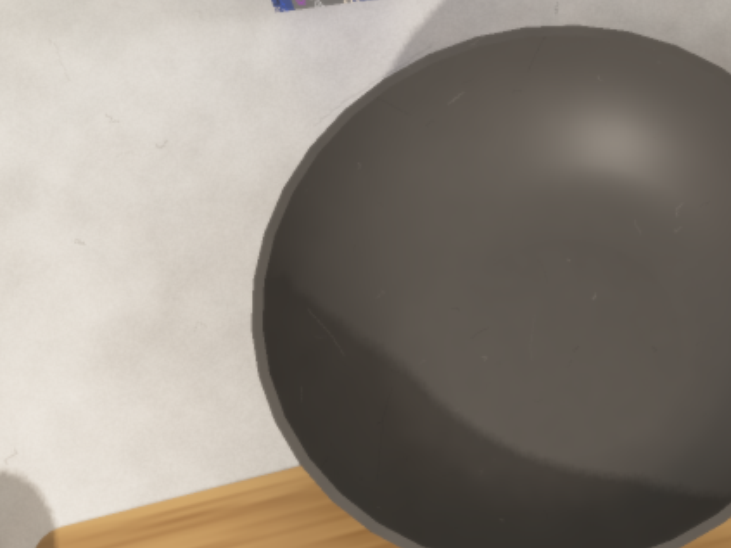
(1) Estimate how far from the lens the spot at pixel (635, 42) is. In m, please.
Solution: Approximately 1.25m
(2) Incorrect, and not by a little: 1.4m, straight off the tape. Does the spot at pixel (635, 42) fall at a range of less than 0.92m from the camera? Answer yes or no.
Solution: No
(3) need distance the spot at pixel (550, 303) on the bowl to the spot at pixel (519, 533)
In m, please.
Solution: Approximately 0.08m
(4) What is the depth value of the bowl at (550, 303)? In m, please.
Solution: Approximately 1.41m
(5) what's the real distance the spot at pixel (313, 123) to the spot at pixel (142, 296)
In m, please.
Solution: Approximately 0.08m
